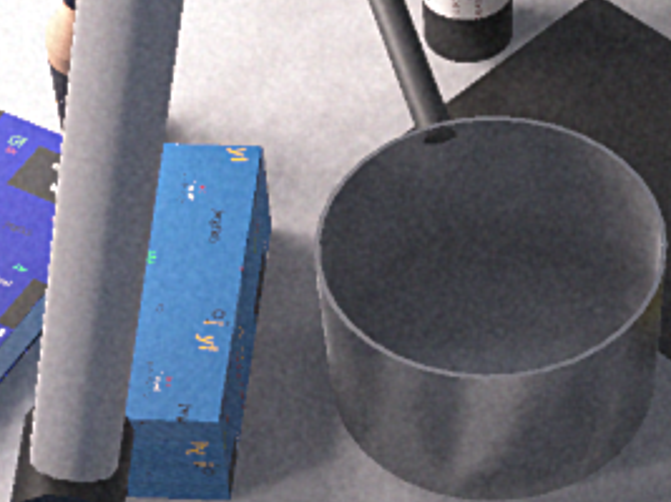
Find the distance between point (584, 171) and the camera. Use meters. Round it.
1.6 m.

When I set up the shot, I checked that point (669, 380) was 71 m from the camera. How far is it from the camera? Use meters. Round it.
That 71 m doesn't fit this picture. I'd estimate 1.6 m.

